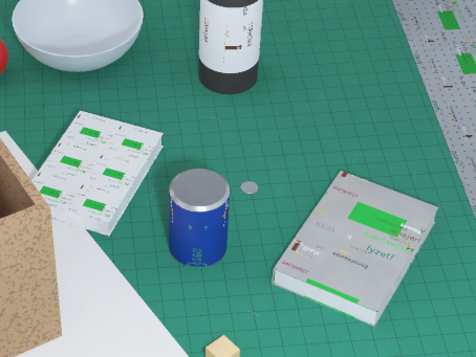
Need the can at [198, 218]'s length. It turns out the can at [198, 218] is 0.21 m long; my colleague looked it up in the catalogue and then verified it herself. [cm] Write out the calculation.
True span: about 21.0 cm, as given
So the length is 21.0 cm.
